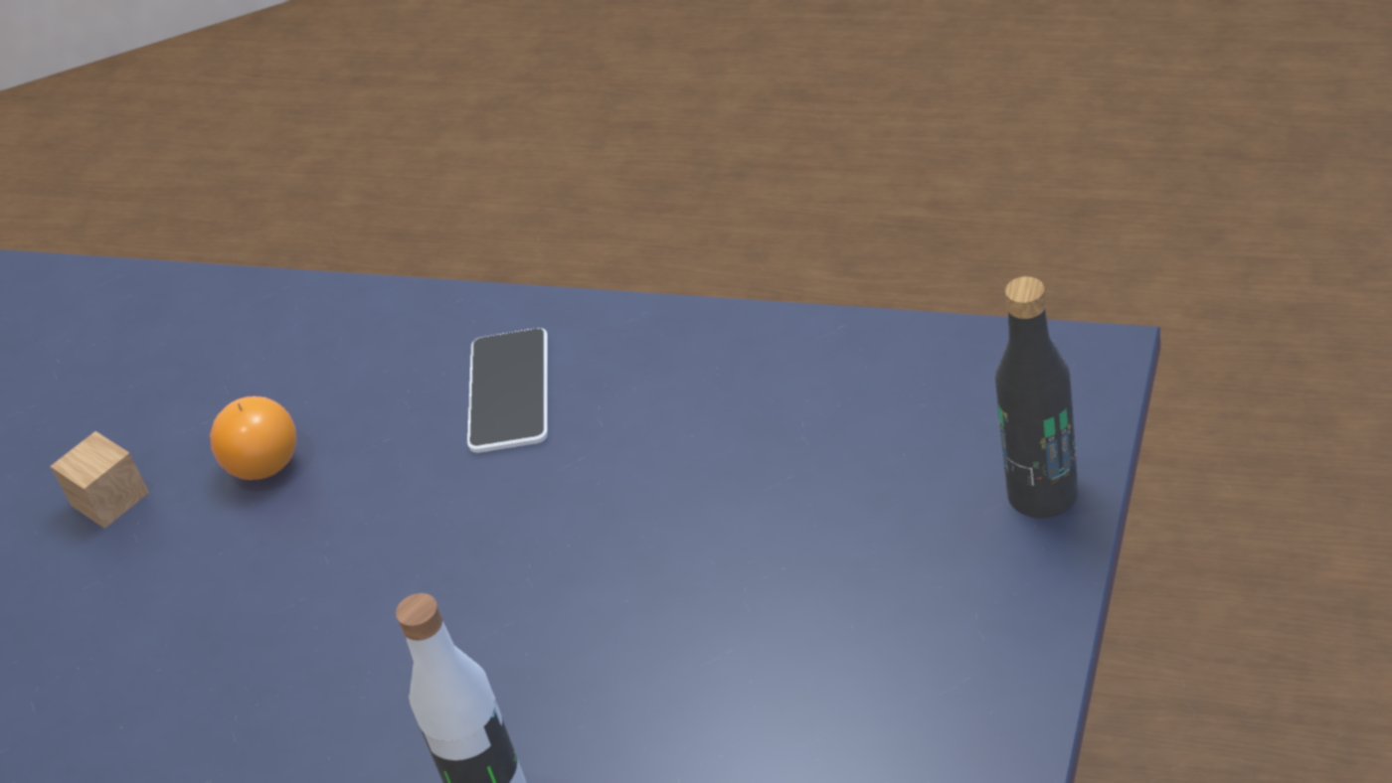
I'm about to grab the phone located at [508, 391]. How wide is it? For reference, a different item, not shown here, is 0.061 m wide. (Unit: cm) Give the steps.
Depth: about 203.7 cm
Opposite edges: (469, 390), (547, 390)
Apparent size = 547 - 469 = 78 px
Focal length: about 2160 px
Real size = depth * apparent size / focal length = 203.7 * 78 / 2160 = 7.4 cm
